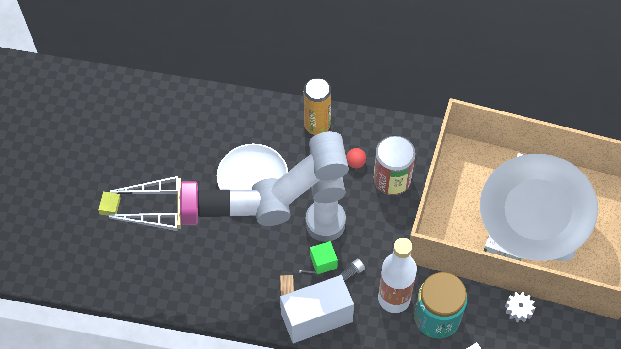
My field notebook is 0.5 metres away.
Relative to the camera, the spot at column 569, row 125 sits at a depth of 2.74 metres.
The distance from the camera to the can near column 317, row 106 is 2.11 metres.
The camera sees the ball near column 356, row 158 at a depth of 2.14 metres.
